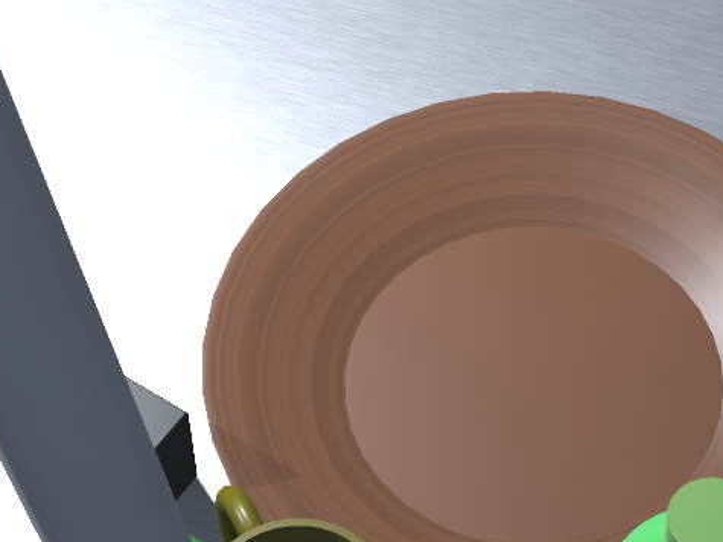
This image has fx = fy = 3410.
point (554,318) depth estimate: 134.3 centimetres.
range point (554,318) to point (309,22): 18.3 centimetres.
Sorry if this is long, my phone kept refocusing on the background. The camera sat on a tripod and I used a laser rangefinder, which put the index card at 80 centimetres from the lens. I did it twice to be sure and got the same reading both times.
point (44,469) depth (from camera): 92.9 centimetres.
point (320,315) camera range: 134.3 centimetres.
